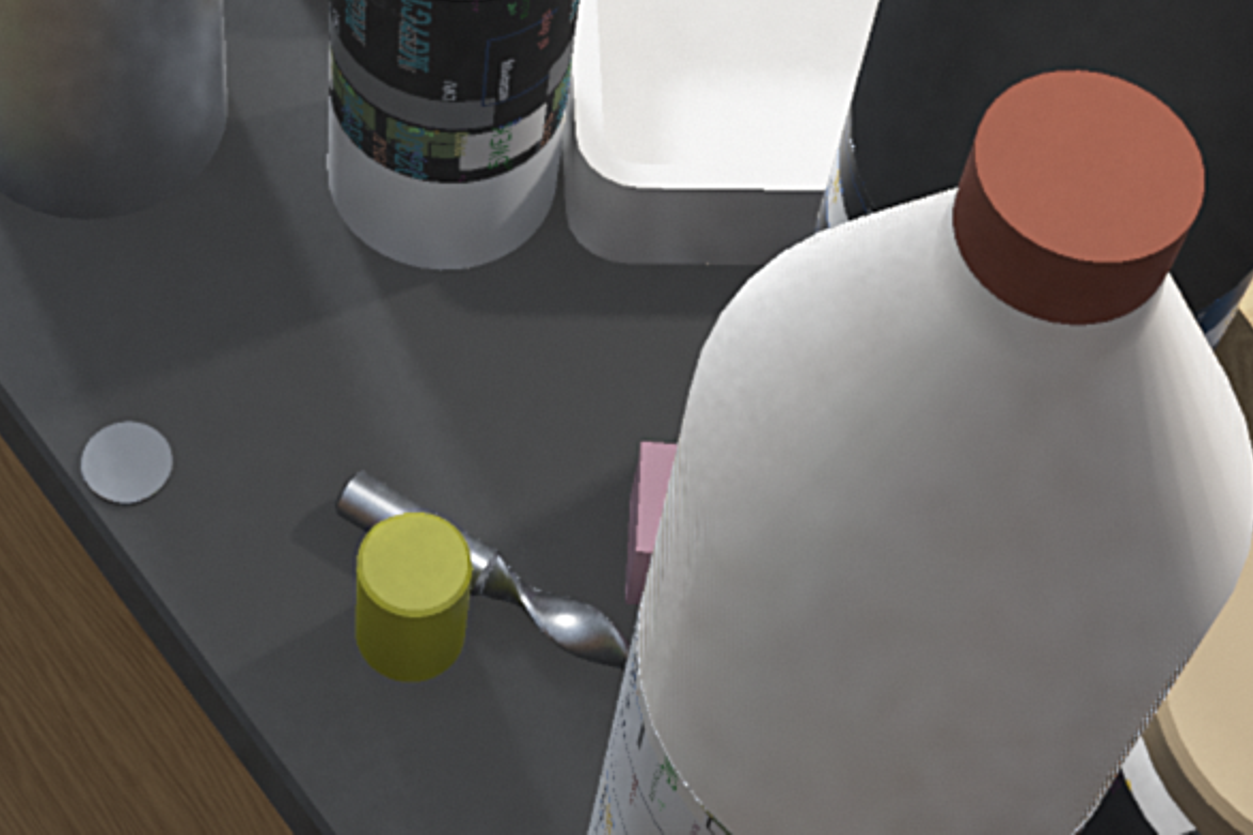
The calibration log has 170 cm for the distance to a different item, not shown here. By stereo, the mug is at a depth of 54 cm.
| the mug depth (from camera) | 54 cm |
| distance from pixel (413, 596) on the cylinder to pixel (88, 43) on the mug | 12.4 cm |
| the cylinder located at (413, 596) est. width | 2 cm |
